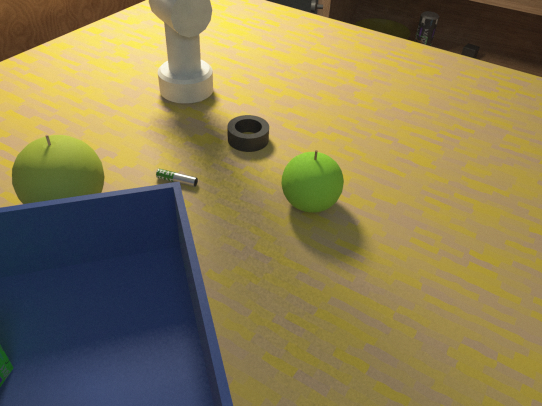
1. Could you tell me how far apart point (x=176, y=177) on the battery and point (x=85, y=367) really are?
220 millimeters
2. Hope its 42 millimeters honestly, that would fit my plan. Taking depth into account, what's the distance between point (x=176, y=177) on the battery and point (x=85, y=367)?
220 millimeters
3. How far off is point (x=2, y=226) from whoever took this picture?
397 millimeters
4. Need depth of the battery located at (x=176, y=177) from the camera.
531 millimeters
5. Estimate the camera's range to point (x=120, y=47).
769 millimeters
